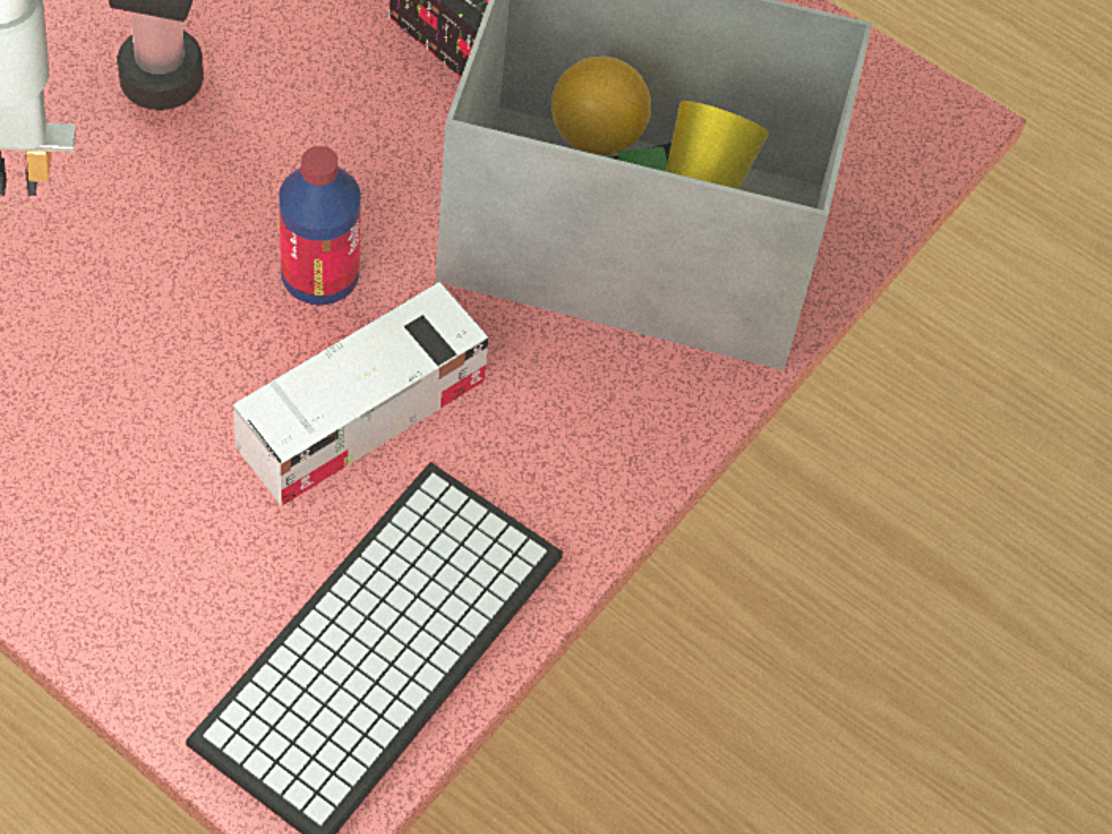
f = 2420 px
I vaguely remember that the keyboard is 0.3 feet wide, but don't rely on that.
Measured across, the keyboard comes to 0.4 feet.
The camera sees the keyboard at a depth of 6 feet.
